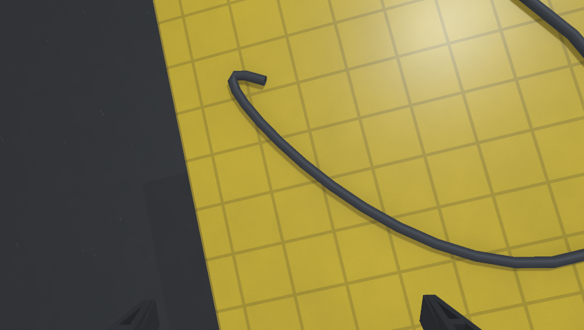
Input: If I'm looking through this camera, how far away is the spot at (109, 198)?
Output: Around 123.9cm.
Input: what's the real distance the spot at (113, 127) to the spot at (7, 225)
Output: Around 47.8cm.
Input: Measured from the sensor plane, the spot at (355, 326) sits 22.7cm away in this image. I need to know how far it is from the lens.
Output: 22.7cm.
